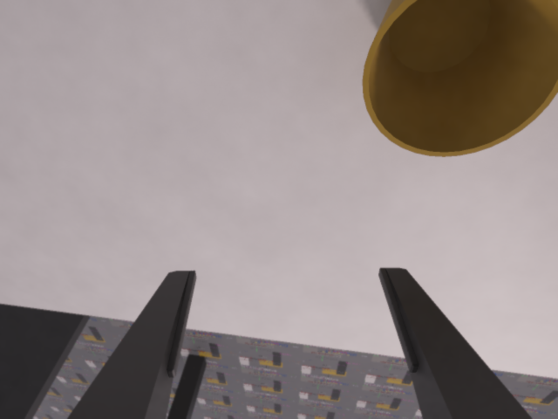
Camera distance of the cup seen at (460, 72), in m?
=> 0.241m.
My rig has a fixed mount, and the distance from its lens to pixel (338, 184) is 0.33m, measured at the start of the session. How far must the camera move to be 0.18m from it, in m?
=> 0.15m.
